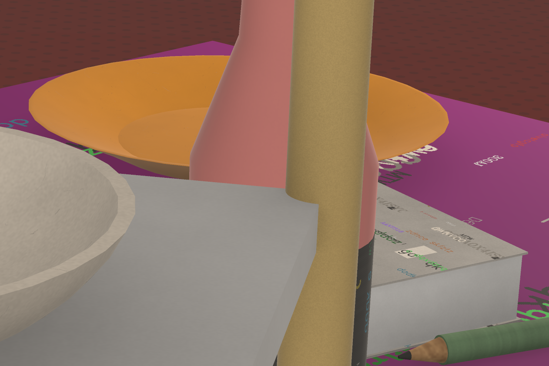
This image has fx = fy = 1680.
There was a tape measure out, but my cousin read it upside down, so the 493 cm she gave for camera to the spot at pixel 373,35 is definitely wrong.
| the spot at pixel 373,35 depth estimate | 436.3 cm. |
